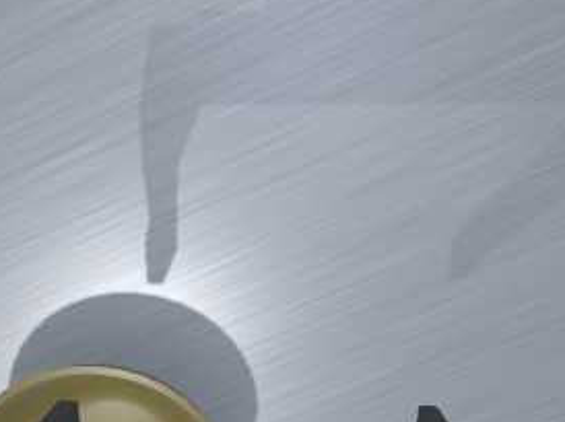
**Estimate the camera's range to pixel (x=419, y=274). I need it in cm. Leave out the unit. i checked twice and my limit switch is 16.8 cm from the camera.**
20.7

